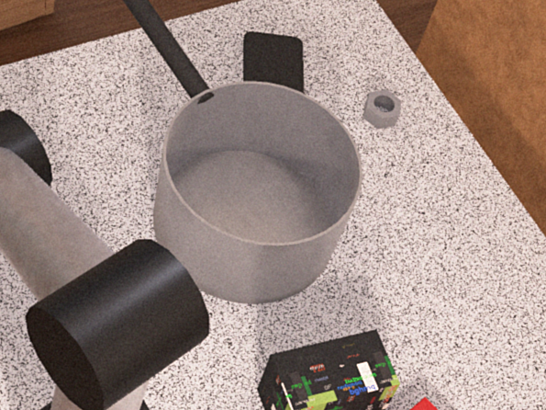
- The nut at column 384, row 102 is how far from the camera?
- 1.52 m
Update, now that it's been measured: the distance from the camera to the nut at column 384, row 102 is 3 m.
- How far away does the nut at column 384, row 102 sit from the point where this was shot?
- 3 m
